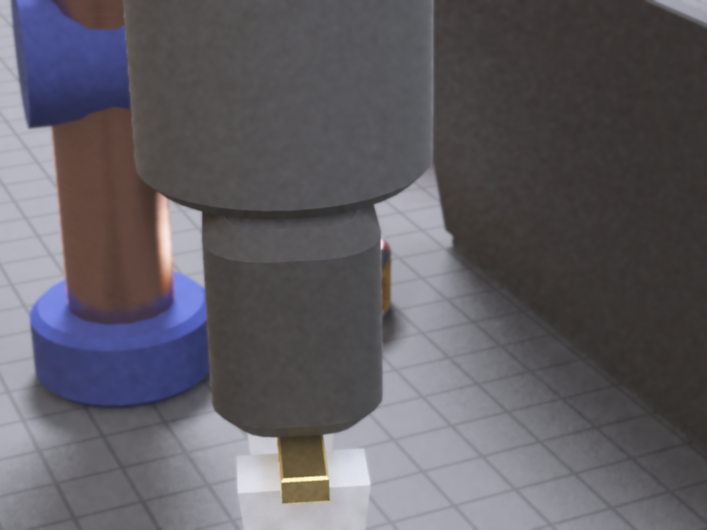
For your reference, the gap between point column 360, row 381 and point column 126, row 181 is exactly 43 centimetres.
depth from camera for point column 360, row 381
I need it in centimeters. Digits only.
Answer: 38.3
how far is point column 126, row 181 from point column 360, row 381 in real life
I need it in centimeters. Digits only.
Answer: 43
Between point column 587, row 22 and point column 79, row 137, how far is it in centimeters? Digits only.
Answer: 25.3
